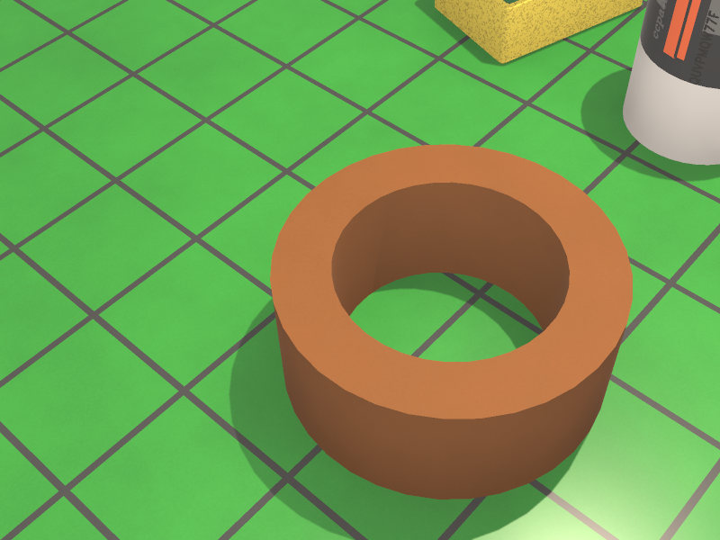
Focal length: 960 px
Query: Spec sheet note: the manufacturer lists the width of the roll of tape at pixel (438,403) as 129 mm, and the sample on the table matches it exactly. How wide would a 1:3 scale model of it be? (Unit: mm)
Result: 43 mm
